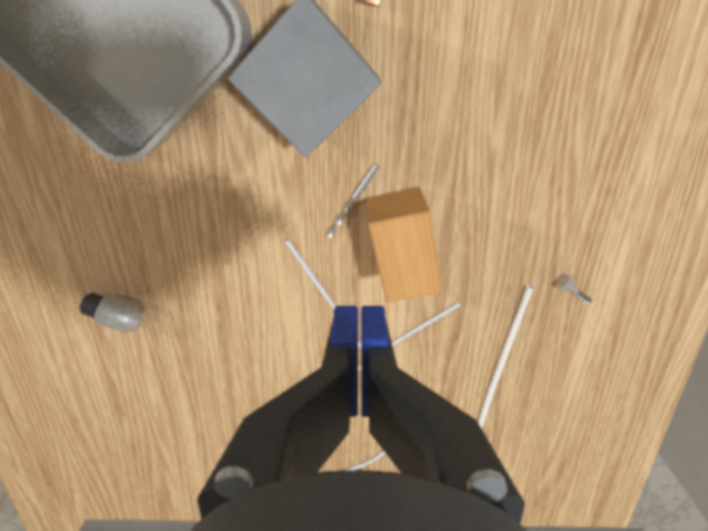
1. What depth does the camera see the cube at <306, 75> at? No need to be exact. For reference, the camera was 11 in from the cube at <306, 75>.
11 in
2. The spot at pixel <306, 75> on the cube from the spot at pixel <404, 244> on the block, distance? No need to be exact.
5 in
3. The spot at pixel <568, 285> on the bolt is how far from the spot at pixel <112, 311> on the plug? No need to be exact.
16 in
